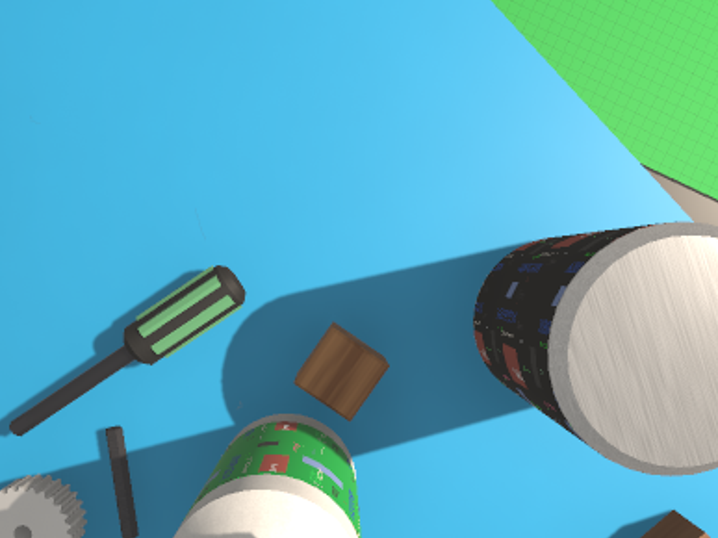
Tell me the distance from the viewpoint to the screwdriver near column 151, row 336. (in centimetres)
26.4
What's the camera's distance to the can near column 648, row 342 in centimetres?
18.1
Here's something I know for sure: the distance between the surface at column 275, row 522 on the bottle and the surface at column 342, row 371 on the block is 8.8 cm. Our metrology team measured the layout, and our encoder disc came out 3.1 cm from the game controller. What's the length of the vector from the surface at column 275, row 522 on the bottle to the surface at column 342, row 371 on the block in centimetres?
8.8
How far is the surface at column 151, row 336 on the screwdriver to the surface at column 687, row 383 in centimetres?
19.9
